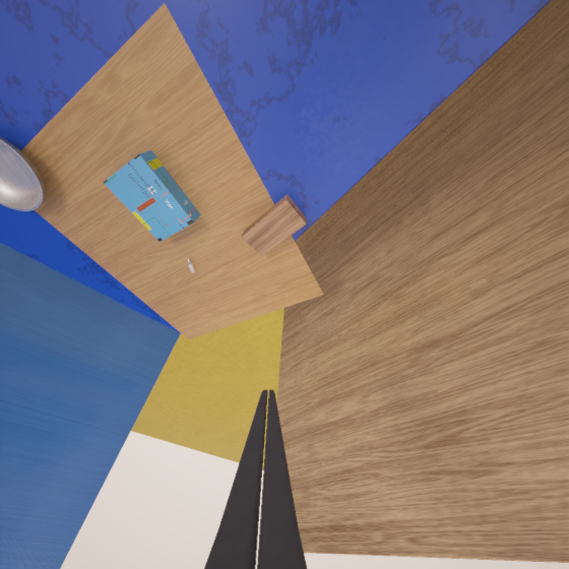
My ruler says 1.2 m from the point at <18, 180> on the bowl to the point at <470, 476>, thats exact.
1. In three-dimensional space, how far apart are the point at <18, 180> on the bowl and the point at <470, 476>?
1.2 m.
